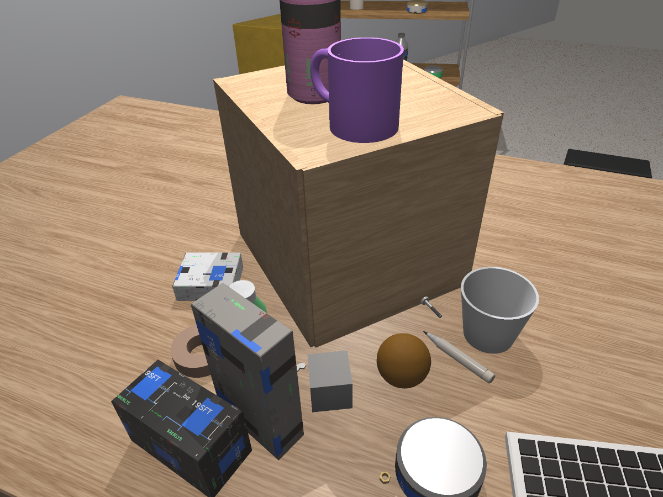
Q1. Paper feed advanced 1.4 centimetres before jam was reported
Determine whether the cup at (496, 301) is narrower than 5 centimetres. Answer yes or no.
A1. No.

